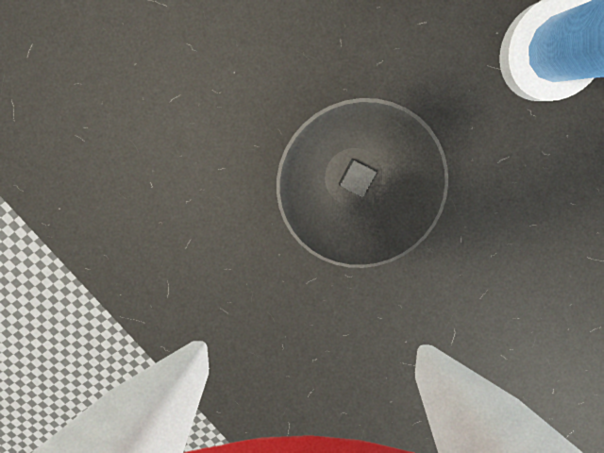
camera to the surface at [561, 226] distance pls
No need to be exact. around 41 cm
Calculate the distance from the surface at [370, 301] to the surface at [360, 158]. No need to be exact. around 17 cm
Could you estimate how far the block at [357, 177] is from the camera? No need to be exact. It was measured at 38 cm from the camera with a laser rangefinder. 38 cm
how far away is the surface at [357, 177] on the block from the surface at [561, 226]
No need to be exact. around 24 cm
